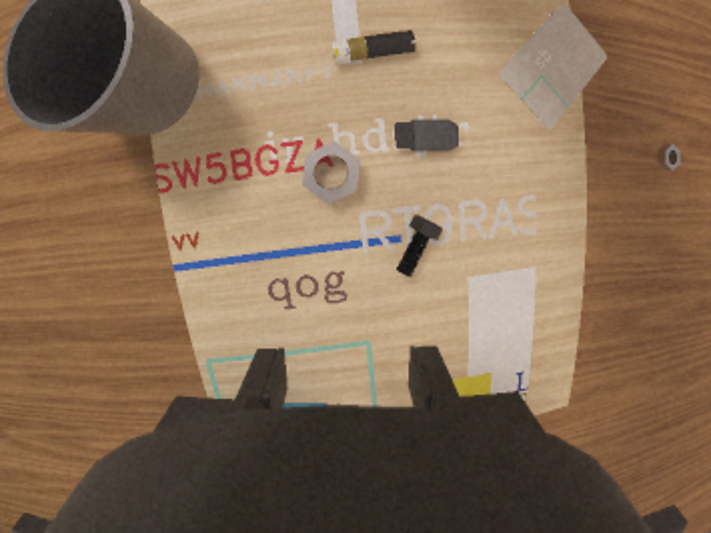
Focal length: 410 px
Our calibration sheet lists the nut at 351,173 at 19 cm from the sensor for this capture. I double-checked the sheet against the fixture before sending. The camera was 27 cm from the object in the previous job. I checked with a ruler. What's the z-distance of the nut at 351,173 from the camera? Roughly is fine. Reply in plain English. The distance from the camera to the nut at 351,173 is 19 cm.
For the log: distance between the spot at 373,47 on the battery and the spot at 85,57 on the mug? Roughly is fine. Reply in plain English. A string stretched from the spot at 373,47 on the battery to the spot at 85,57 on the mug would measure 14 cm.
